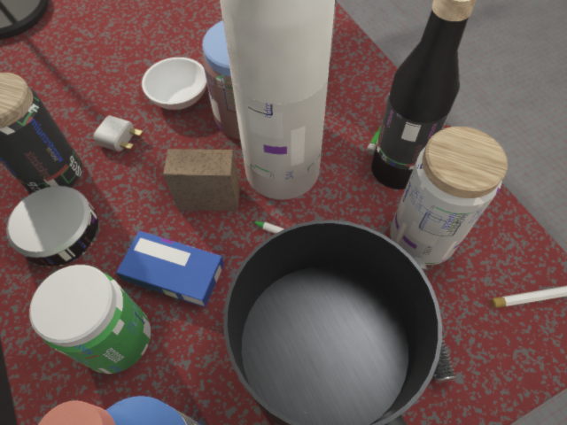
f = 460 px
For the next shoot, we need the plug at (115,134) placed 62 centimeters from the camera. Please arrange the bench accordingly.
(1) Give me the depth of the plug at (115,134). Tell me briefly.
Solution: Estimated at 54.5 centimeters.
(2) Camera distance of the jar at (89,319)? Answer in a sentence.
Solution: It's roughly 34.3 centimeters from the lens.
